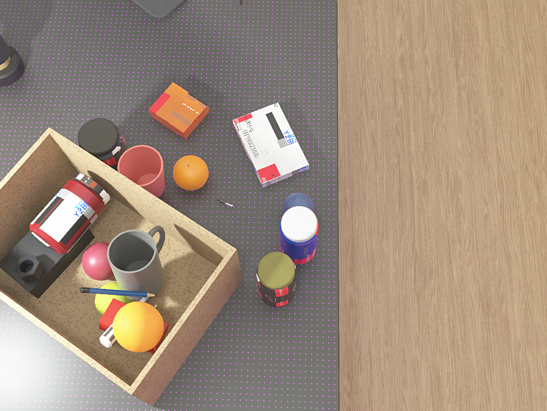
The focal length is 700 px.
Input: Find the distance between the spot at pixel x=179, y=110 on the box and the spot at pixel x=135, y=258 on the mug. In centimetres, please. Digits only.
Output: 30.9
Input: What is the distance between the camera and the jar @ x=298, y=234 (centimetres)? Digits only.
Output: 112.9
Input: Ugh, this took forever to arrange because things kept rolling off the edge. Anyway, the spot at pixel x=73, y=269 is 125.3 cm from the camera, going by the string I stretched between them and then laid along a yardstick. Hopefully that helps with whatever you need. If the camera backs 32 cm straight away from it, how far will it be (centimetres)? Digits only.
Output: 157.3
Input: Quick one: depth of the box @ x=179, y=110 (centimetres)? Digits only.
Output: 133.4
